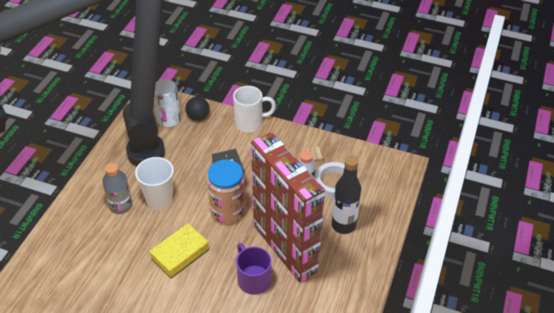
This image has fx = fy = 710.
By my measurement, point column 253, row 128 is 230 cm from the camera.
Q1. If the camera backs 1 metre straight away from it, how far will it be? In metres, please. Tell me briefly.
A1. It works out to 3.3 metres.

